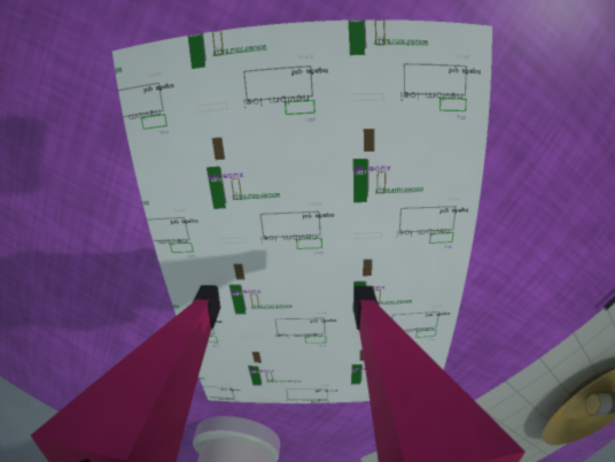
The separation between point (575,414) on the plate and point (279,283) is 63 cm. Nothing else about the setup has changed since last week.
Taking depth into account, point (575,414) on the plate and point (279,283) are 63 cm apart.
